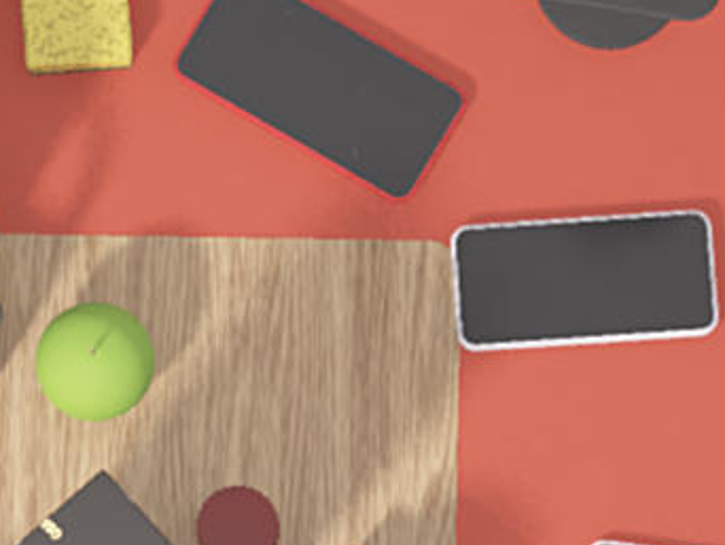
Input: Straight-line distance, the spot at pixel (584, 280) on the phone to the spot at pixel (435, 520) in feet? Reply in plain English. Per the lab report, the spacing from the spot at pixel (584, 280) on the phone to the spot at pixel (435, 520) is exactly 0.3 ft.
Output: Straight line: 0.3 ft.
